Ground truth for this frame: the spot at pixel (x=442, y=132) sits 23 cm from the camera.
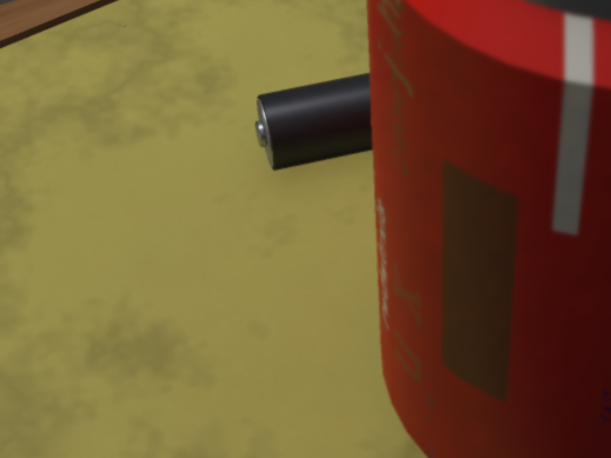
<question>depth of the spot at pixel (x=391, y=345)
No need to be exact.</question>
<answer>29 cm</answer>
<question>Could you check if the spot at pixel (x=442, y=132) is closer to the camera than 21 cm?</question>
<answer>Nope</answer>
